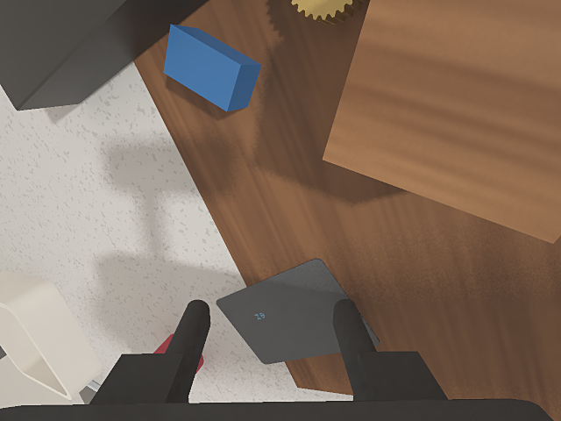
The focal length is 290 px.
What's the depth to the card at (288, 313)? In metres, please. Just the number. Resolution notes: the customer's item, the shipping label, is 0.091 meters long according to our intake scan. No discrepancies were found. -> 0.158
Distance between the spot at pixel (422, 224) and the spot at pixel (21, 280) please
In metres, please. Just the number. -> 0.385
